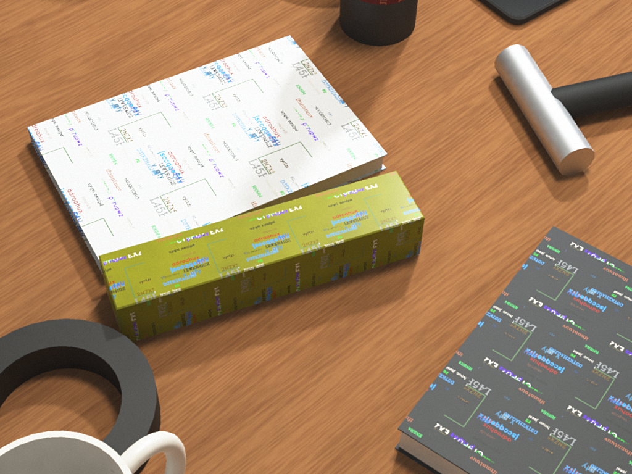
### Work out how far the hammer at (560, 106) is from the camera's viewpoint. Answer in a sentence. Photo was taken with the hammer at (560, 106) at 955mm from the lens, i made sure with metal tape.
You said it's 955mm.

